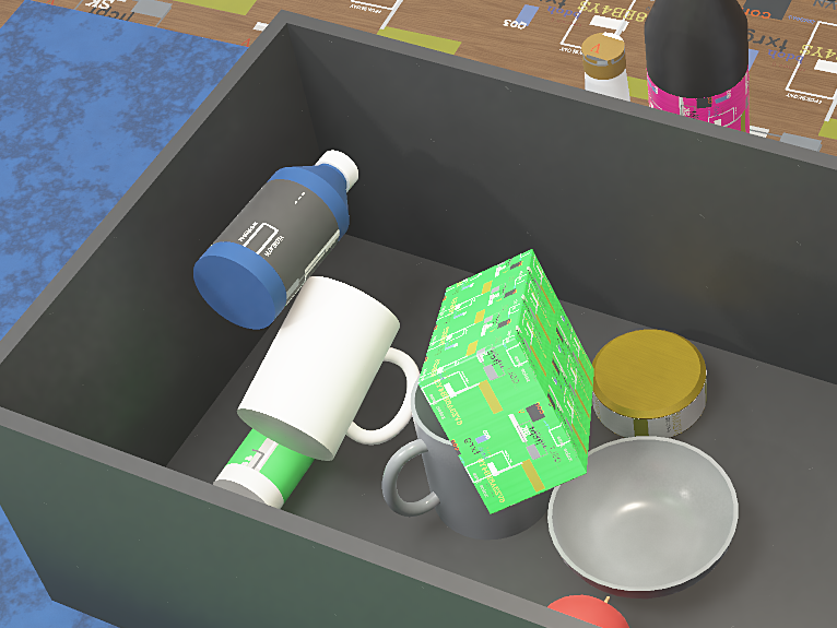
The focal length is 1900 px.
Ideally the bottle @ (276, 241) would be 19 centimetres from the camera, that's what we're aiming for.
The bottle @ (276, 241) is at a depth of 128.4 centimetres.
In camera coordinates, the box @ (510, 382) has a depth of 109.7 centimetres.
